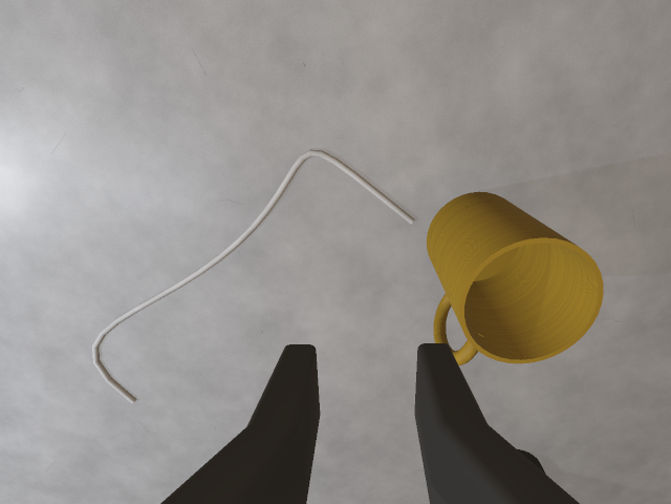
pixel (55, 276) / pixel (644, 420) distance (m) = 0.604
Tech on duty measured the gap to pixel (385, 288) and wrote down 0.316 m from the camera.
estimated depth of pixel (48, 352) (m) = 0.363
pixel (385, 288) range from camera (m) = 0.316
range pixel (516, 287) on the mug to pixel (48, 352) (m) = 0.419
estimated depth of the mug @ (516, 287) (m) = 0.27
